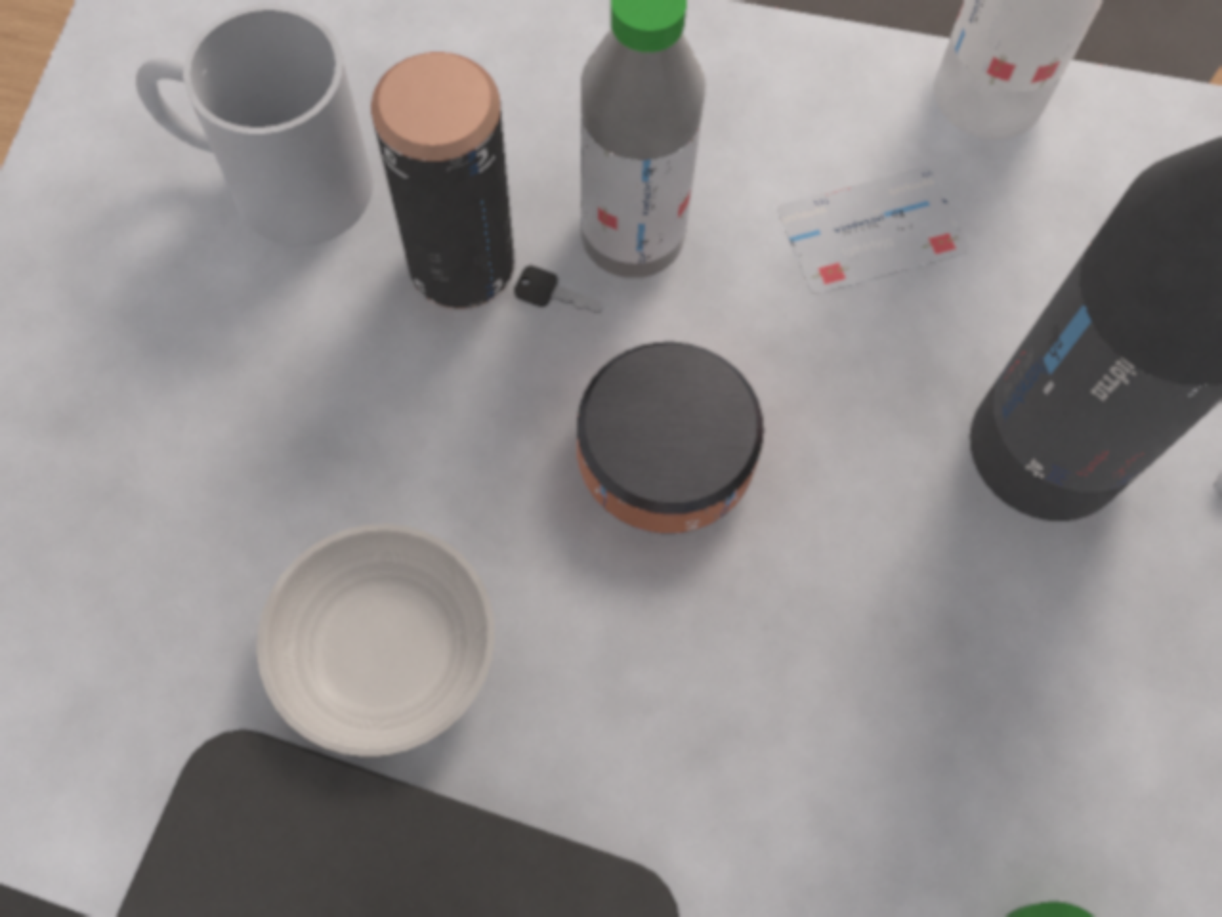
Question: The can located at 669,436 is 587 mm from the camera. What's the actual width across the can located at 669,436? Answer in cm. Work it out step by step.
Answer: Distance = 58.7 cm, as given
Opposite edges: (577, 437), (762, 437)
Apparent size = 762 - 577 = 185 px
Focal length: about 1320 px
True size = distance * apparent size / focal length = 58.7 * 185 / 1320 = 8.2 cm
